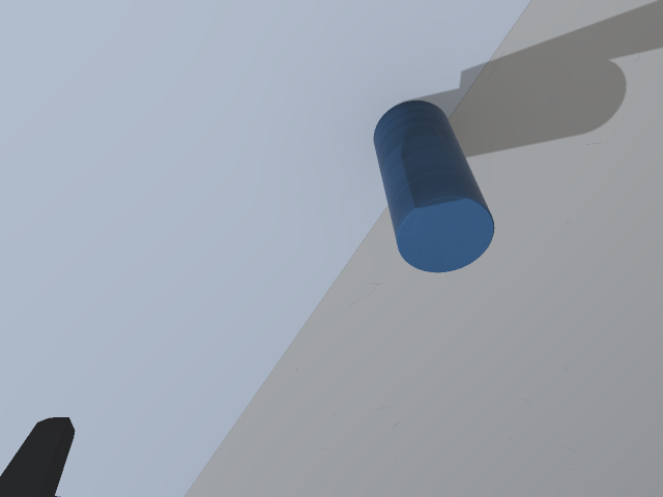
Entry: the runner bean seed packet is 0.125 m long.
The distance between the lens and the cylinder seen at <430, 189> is 0.127 m.
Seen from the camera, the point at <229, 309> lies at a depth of 0.205 m.
